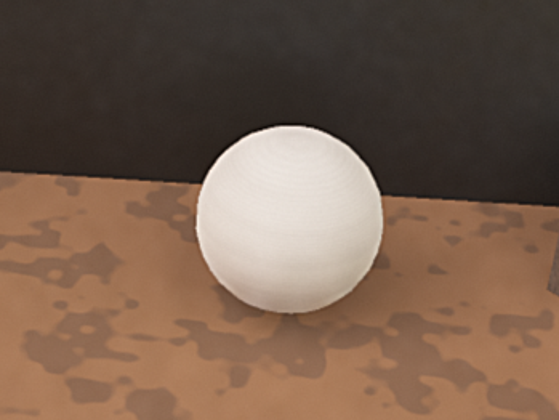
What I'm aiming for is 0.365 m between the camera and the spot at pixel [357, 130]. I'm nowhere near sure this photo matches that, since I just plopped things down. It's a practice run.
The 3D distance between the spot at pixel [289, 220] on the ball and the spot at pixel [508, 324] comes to 0.041 m.
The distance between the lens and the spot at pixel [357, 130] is 0.268 m.
